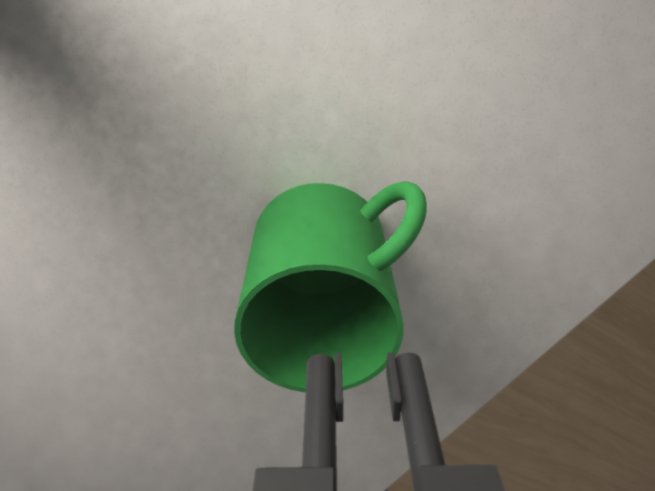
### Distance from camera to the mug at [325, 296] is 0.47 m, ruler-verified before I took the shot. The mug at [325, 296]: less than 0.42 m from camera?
No

